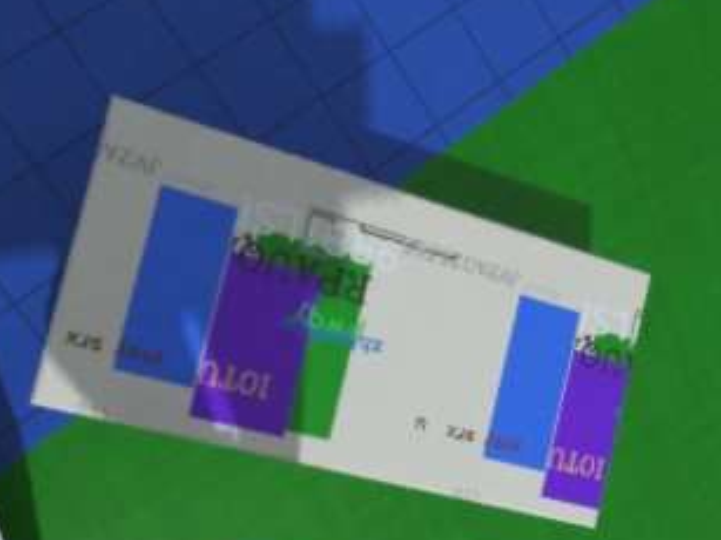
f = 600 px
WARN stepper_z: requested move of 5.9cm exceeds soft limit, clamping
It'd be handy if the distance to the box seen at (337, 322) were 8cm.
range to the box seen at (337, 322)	12cm.
